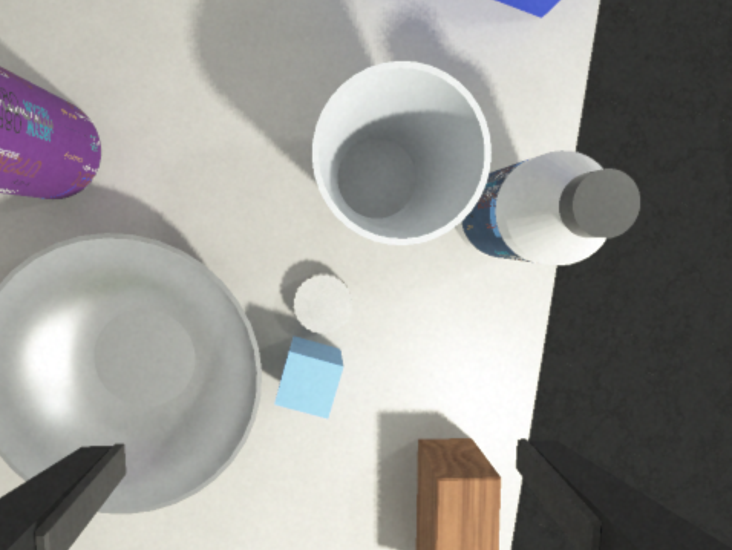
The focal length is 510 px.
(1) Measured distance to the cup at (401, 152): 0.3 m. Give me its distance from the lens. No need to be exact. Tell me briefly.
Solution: Based on your figure, 0.3 m.
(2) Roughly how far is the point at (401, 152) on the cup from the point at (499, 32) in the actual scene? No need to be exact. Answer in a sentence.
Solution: It comes to 0.09 m.
